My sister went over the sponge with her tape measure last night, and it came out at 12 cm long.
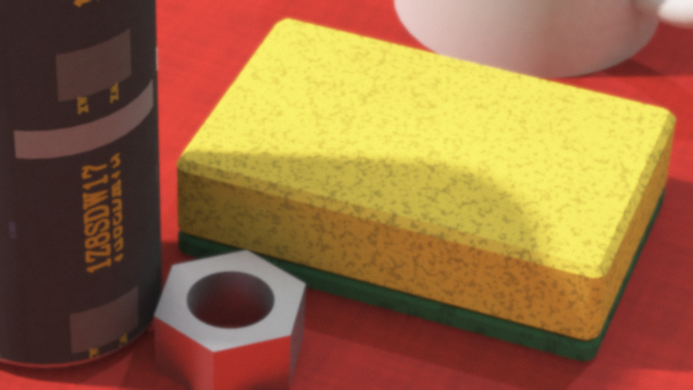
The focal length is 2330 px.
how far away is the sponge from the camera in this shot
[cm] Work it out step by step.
True size = 12.0 cm, as given
Endpoints: (205, 122), (645, 241)
Size in pixels = sqrt((645 - 205)^2 + (241 - 122)^2) = 456 px
Depth = focal length * true size / size in pixels = 2330 * 12.0 / 456 = 61.3 cm
